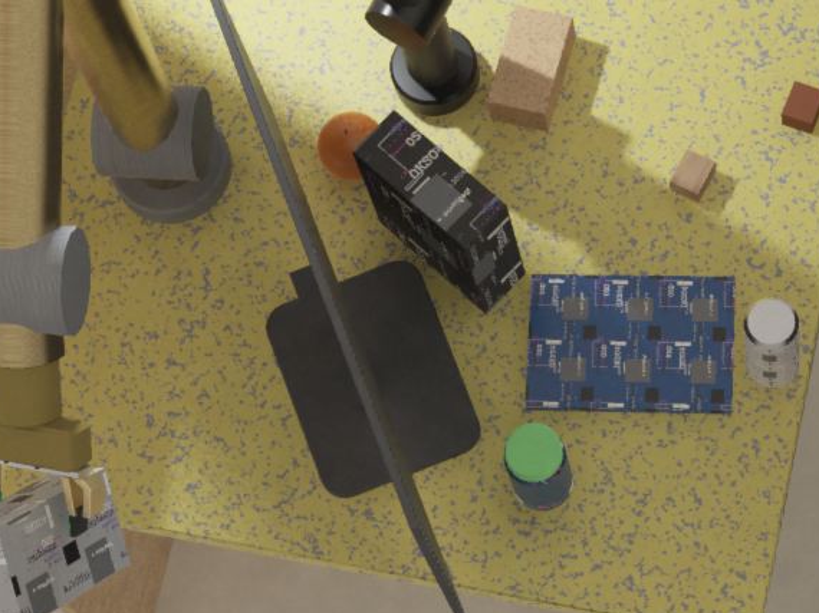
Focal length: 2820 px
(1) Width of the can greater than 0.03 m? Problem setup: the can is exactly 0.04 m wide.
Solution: yes
